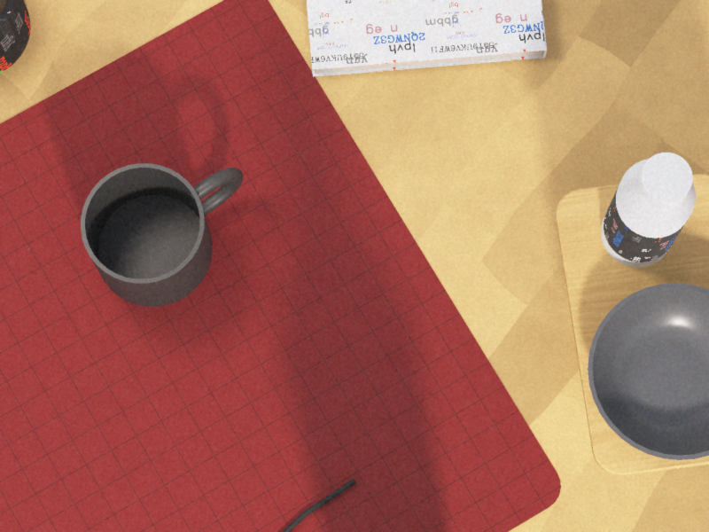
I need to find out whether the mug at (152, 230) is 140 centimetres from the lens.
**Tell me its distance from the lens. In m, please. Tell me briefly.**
I'd say 1.45 m.

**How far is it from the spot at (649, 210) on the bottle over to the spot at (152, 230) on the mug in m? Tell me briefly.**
Straight line: 0.4 m.

